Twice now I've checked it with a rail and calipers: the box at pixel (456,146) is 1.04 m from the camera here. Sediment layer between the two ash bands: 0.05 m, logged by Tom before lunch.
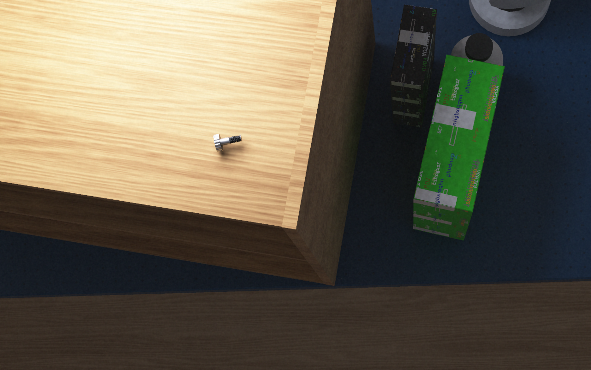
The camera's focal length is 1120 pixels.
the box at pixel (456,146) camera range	1.04 m.
